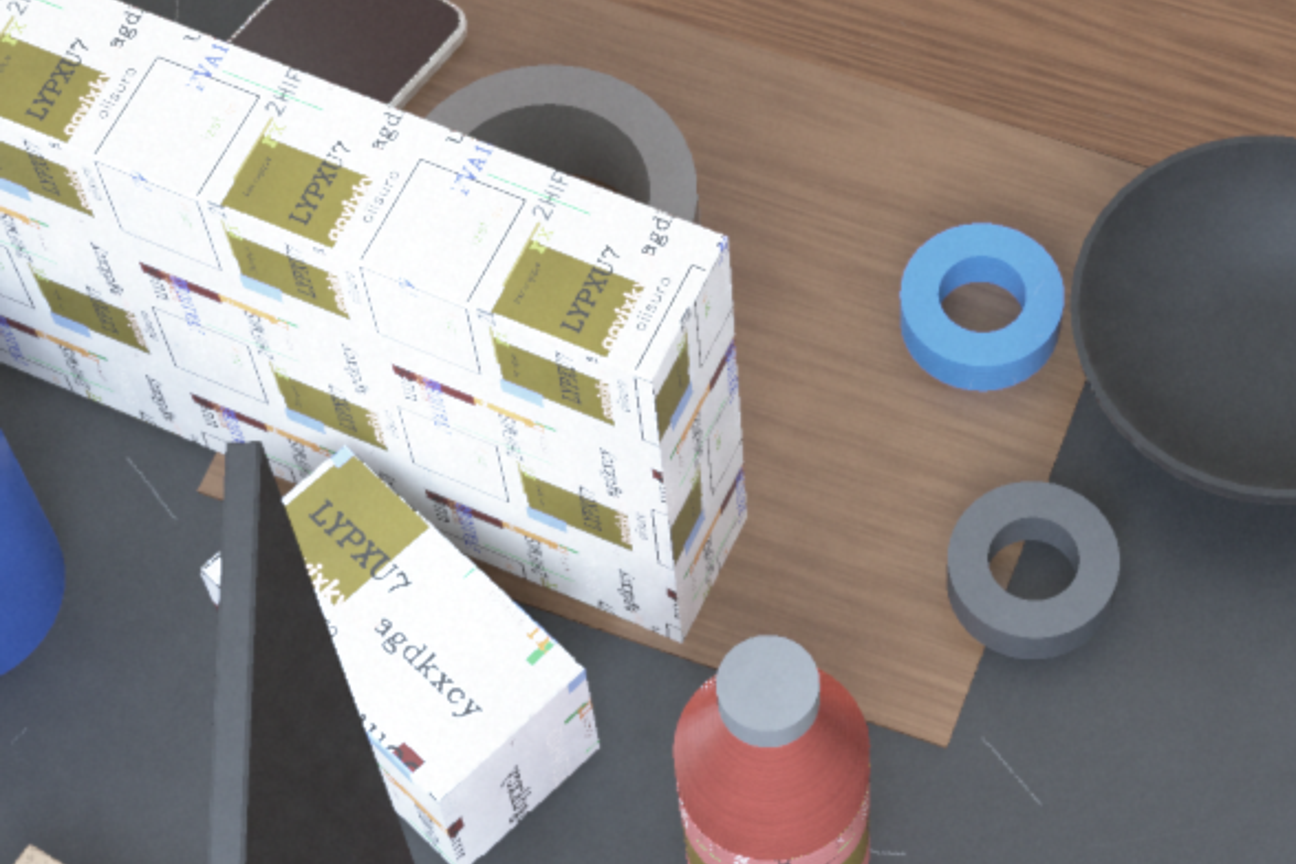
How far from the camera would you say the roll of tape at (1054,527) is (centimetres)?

About 113.4 cm.

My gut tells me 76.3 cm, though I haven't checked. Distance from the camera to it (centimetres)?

About 113.4 cm.

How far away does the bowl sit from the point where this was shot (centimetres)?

About 118.5 cm.

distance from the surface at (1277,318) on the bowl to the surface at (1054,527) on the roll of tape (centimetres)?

About 12.4 cm.

